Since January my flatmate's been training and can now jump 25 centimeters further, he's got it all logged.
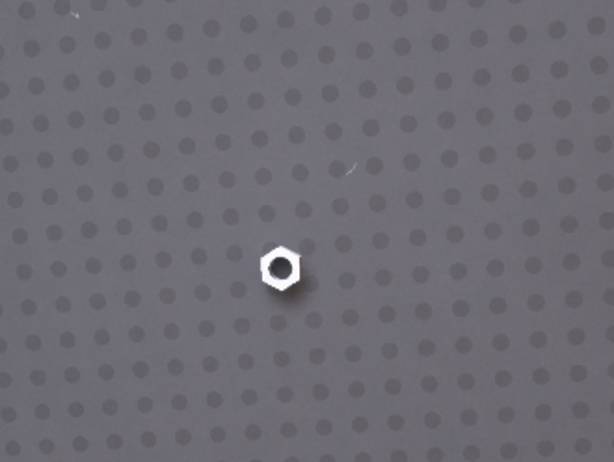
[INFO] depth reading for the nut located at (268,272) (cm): 27
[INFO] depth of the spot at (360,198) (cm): 28
